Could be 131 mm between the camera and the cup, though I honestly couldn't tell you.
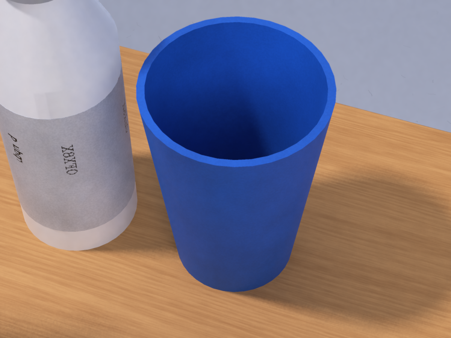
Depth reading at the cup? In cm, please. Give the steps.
Actual size ≈ 6.8 cm
Edges: (143, 125), (313, 175)
Size in the image = sqrt((313 - 143)^2 + (175 - 125)^2) = 177 px
Focal length ≈ 1040 px
Depth = focal length * actual size / size in the image = 1040 * 6.8 / 177 = 40.0 cm
